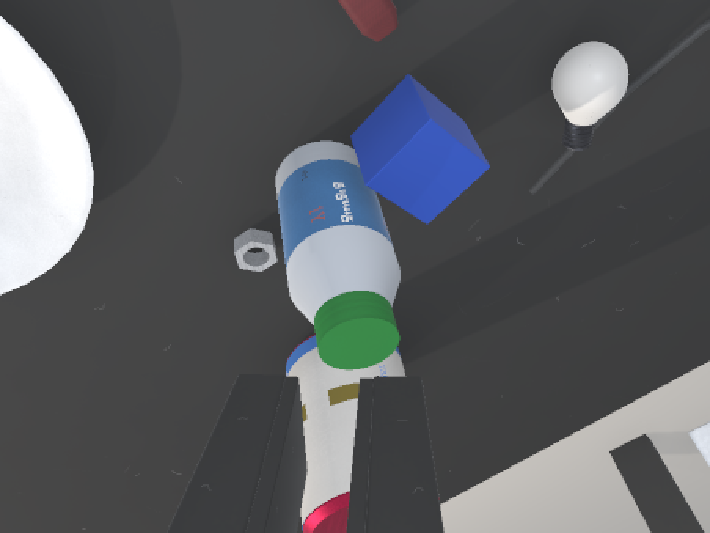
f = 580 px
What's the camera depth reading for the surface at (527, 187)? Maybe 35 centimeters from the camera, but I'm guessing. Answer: 30.7 centimeters
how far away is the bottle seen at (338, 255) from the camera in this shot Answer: 21.5 centimeters
